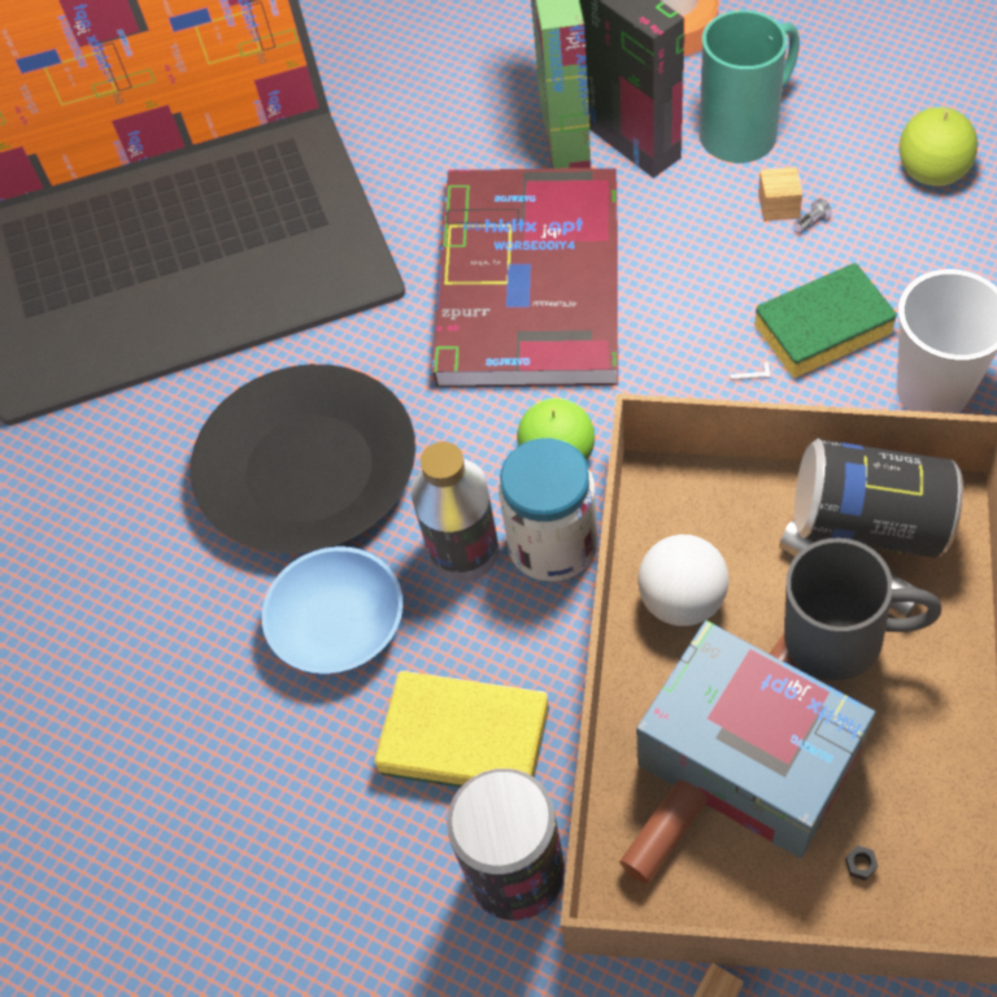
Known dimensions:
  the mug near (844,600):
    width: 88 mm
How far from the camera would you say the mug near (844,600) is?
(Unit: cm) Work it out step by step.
Physical size ≈ 8.8 cm, as given
Endpoints: (785, 644), (888, 572)
Size in pixels = √((888 - 785)² + (644 - 572)²) = 126 px
Focal length ≈ 1410 px
Distance = focal length · physical size / size in pixels = 1410 · 8.8 / 126 = 98.5 cm
